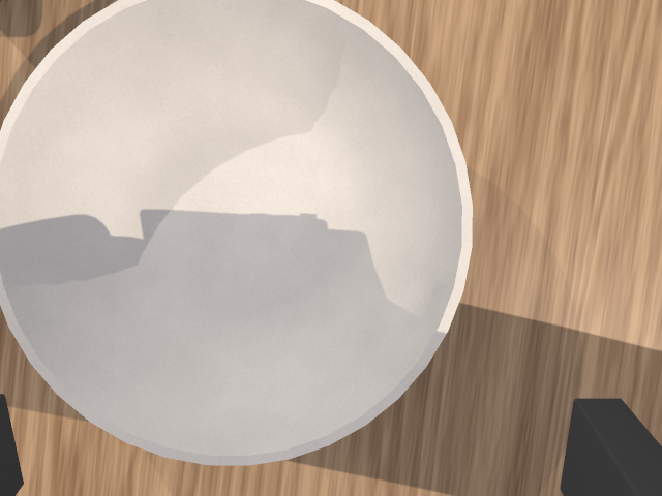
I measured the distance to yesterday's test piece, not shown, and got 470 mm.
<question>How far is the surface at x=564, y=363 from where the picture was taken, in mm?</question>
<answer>That's 209 mm.</answer>
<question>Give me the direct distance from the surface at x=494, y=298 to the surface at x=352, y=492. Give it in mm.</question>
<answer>Just about 85 mm.</answer>
